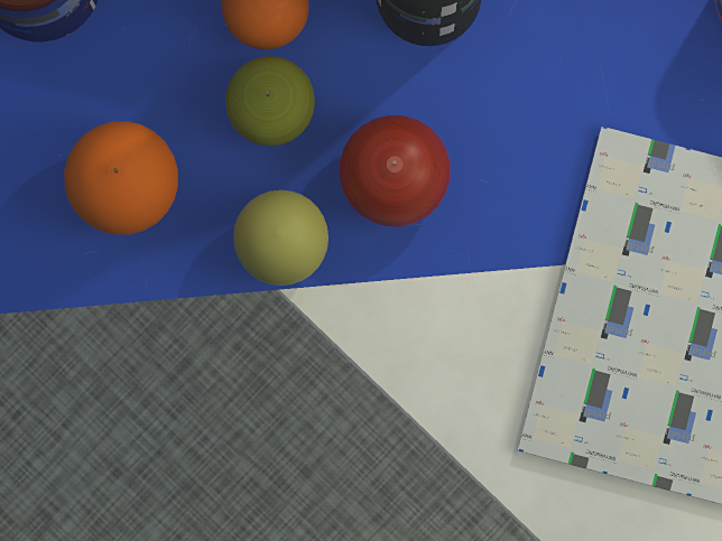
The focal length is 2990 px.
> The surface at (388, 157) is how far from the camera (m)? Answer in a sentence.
The distance from the camera to the surface at (388, 157) is 2.06m.
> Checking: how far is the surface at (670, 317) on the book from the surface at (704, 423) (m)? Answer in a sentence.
The Euclidean distance from the surface at (670, 317) on the book to the surface at (704, 423) measures 0.08m.
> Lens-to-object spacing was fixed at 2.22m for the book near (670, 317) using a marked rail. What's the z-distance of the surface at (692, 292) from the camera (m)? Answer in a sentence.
The distance between the lens and the surface at (692, 292) is 2.22m.
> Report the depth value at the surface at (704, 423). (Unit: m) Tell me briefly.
The depth of the surface at (704, 423) is 2.21m.
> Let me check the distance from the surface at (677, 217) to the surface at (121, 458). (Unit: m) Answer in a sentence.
The straight-line distance between the surface at (677, 217) and the surface at (121, 458) is 0.86m.
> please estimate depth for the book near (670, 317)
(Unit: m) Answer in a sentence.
Along the camera's viewing axis, the book near (670, 317) is 2.22m out.
